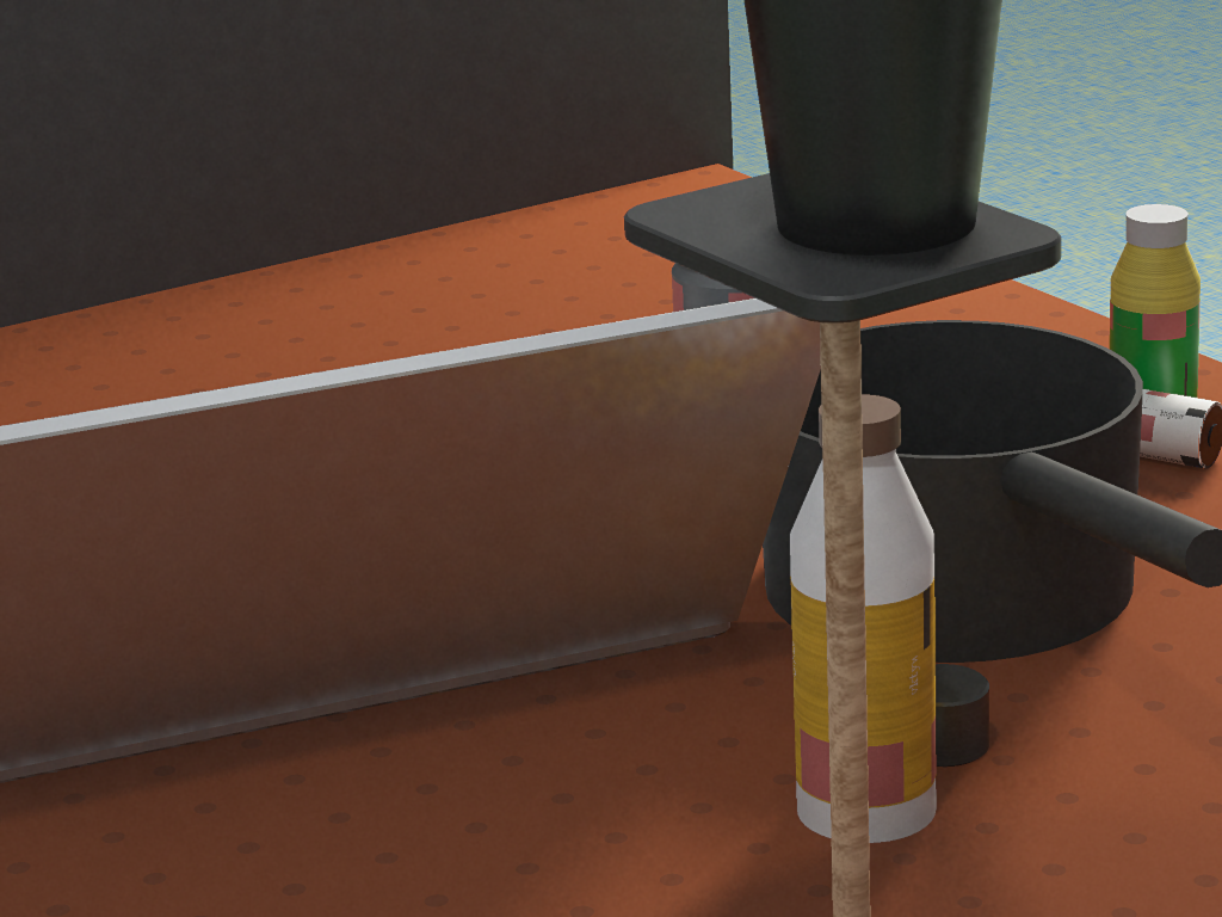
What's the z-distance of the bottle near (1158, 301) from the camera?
About 149.5 centimetres
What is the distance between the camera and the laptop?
About 118.3 centimetres
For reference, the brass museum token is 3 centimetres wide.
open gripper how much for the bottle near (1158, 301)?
About 4.4 centimetres
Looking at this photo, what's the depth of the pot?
About 125.5 centimetres
